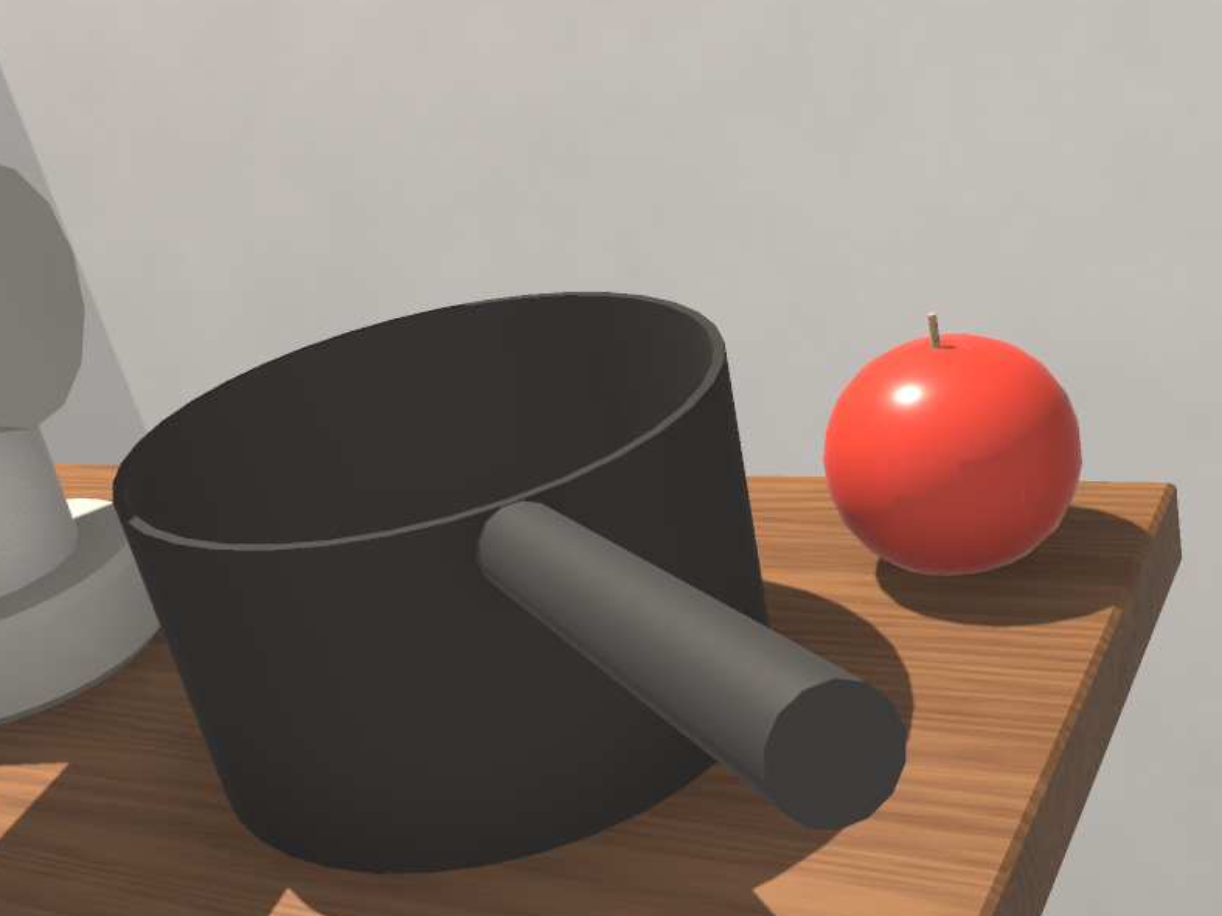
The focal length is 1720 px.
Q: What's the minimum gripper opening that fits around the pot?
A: 16 cm.
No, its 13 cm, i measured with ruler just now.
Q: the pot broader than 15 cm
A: Nope.
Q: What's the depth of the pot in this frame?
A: 33 cm.
